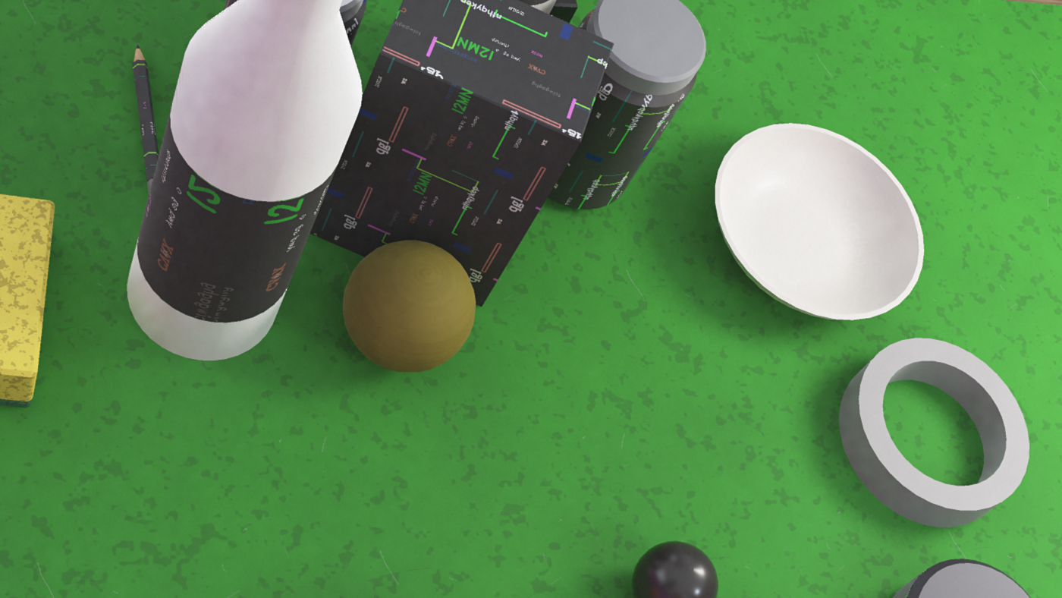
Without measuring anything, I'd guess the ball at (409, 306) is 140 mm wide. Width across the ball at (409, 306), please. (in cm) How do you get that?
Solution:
Depth ≈ 88.2 cm
Edge pixels: (343, 306), (475, 306)
Apparent size = 475 − 343 = 132 px
Focal length ≈ 1780 px
Physical size = depth × apparent size ÷ focal length = 88.2 × 132 ÷ 1780 = 6.5 cm
